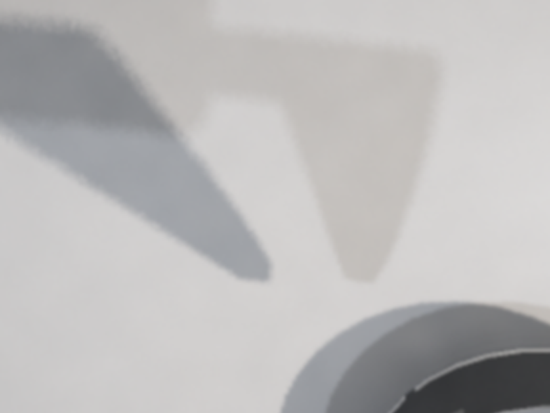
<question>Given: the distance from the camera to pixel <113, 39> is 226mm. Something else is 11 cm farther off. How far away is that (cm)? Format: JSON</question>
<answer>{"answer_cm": 33.6}</answer>
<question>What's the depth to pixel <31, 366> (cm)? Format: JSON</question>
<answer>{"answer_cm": 26.3}</answer>
